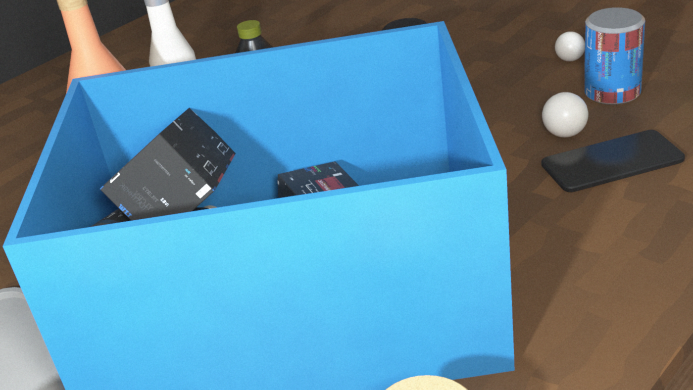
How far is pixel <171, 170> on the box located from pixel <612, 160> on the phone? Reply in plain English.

In the real scene, pixel <171, 170> on the box and pixel <612, 160> on the phone are separated by 540 millimeters, point to point.

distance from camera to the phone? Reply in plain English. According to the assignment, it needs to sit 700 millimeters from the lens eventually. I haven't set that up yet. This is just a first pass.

In camera coordinates, the phone has a depth of 1066 millimeters.

